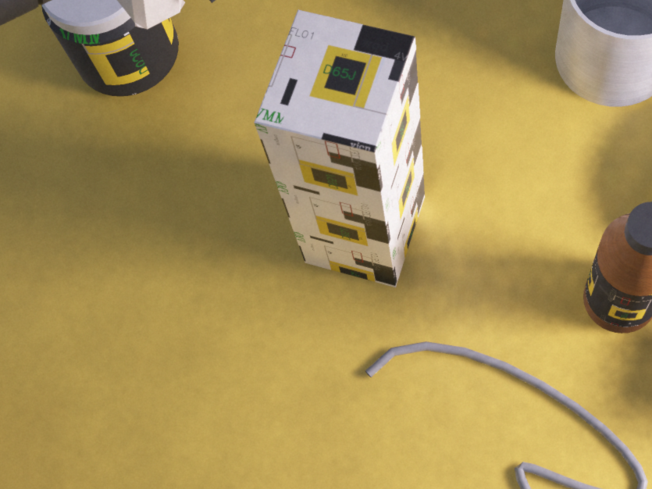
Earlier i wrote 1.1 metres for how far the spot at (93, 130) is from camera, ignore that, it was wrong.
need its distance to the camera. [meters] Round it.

Roughly 0.87 metres.

